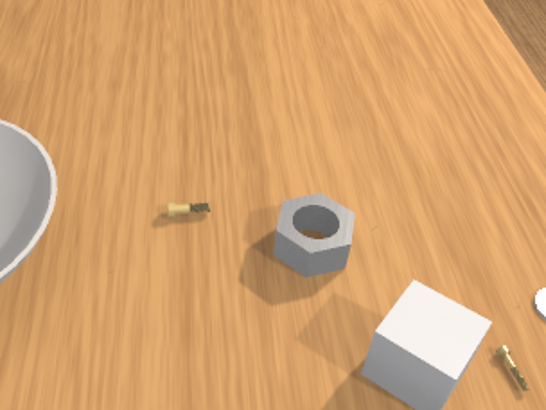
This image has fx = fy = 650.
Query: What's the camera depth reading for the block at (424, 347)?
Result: The z-distance from the camera to the block at (424, 347) is 28.7 centimeters.
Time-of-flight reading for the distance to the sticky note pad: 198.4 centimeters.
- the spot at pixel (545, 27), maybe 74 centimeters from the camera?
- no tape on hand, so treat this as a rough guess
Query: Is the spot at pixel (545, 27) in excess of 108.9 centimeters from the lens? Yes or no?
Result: yes
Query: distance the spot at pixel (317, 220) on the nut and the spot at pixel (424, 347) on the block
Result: The direct distance between the spot at pixel (317, 220) on the nut and the spot at pixel (424, 347) on the block works out to 10.5 centimeters.
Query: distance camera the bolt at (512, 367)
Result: Along the camera's viewing axis, the bolt at (512, 367) is 32.2 centimeters out.
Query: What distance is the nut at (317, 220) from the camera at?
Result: The nut at (317, 220) has a depth from the camera of 37 centimeters.
